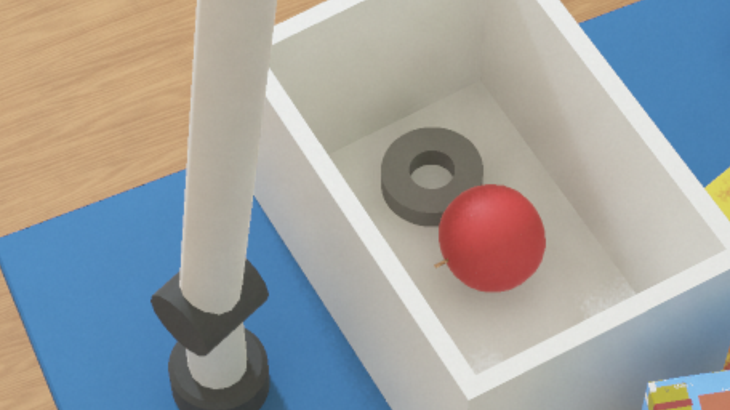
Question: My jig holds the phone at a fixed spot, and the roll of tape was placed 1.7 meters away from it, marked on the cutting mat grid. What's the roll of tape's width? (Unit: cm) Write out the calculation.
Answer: Distance from the camera ≈ 170.0 cm (your figure)
Endpoints: (389, 207), (465, 137)
Span in pixels = √((465 - 389)² + (207 - 137)²) = 103 px
Focal length ≈ 2360 px
Physical span = distance from the camera · span in pixels / focal length = 170.0 · 103 / 2360 = 7.4 cm
